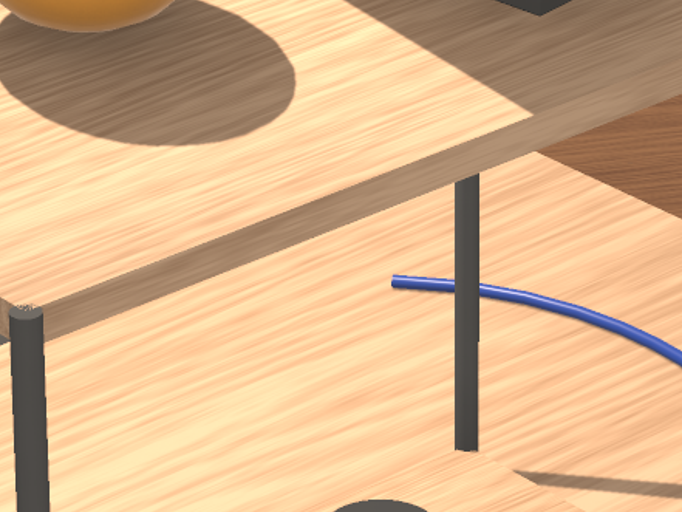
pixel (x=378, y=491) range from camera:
197 cm.
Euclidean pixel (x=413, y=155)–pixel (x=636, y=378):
59 cm.
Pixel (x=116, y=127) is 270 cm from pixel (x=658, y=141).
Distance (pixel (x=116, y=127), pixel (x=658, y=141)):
270 cm.
